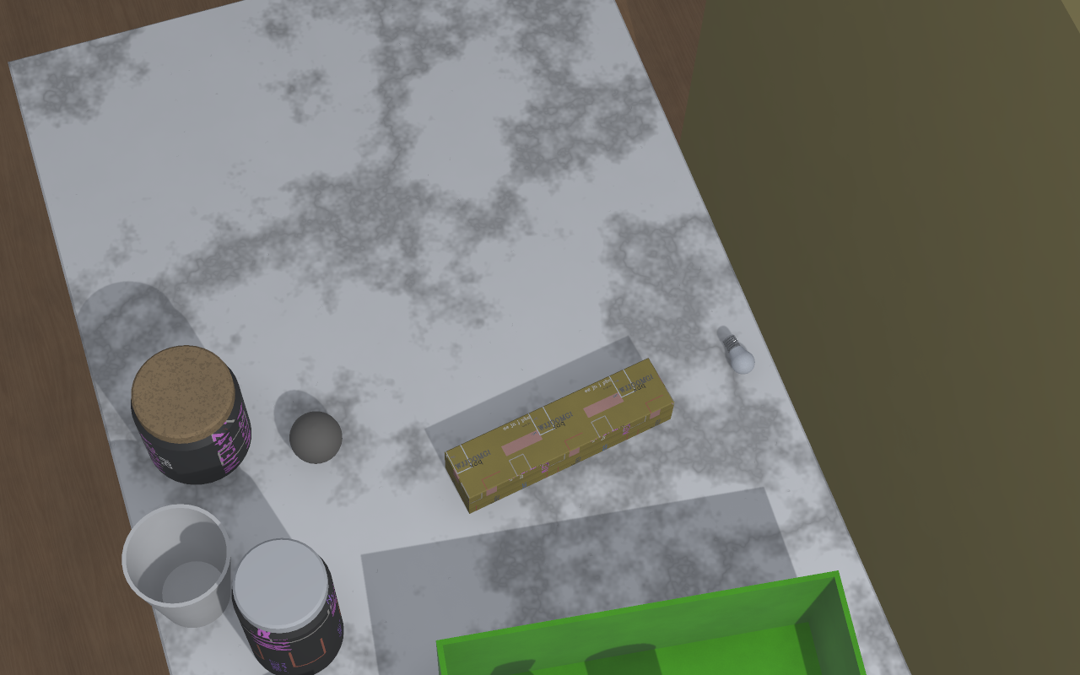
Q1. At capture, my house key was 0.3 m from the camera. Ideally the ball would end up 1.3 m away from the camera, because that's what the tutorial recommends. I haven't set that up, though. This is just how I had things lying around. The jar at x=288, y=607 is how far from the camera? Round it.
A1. 1.3 m.

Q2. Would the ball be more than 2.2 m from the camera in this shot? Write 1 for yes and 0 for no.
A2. 0

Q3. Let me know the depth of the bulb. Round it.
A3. 1.5 m.

